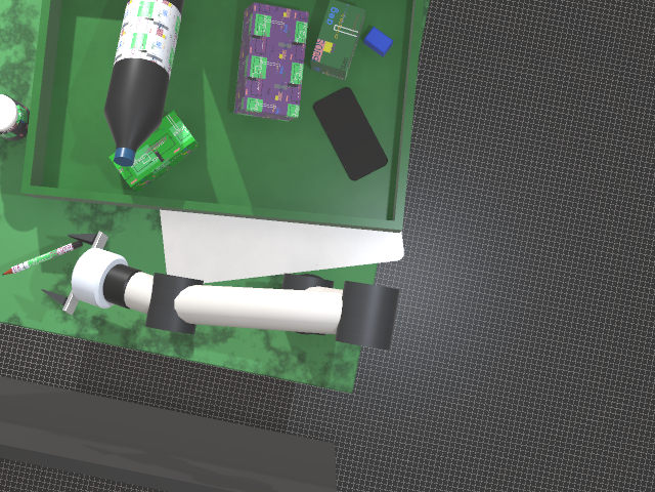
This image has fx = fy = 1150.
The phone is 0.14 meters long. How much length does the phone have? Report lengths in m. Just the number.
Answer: 0.14
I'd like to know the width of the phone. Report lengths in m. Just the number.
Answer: 0.06
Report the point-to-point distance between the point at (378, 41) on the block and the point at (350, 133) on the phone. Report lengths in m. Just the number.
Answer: 0.15
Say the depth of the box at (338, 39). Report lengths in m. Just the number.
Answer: 1.76
